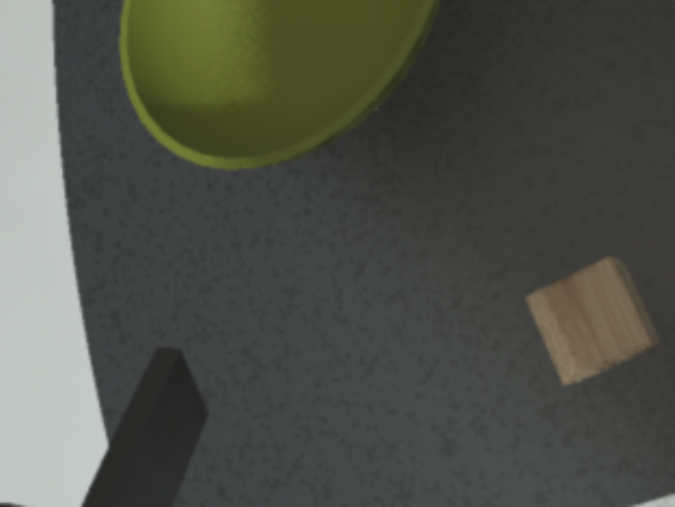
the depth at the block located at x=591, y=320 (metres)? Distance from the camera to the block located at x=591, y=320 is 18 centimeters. 0.18 m, going by the figure you gave.
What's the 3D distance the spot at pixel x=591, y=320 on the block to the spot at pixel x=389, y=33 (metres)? It comes to 0.109 m.
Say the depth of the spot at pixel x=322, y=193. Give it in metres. That's 0.246 m.
